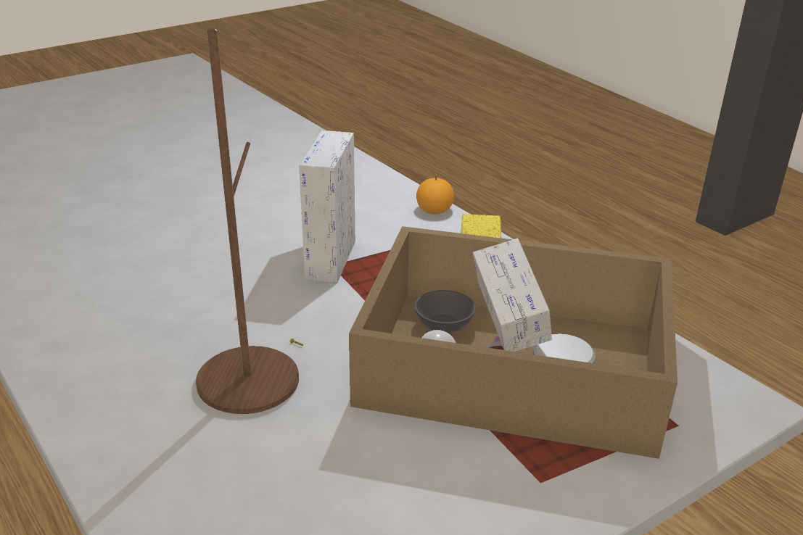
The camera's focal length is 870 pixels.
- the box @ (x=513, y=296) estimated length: 14.6 cm
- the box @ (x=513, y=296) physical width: 7.3 cm
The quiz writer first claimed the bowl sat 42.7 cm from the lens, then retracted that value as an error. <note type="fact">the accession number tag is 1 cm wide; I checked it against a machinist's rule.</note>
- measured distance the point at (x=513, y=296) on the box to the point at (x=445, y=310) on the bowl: 21.4 cm
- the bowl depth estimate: 134 cm
